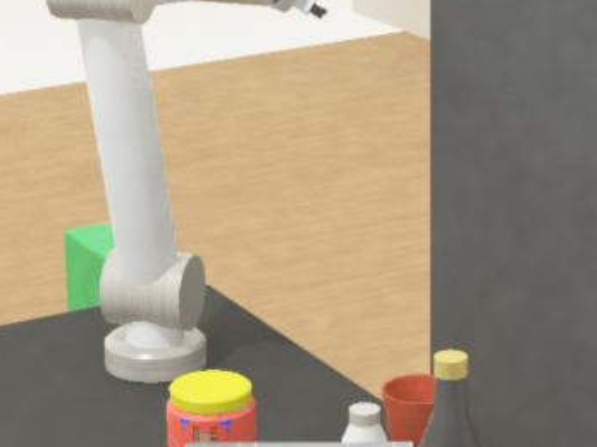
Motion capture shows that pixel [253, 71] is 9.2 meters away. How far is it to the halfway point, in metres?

4.6 meters

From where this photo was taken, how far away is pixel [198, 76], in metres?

9.15 meters

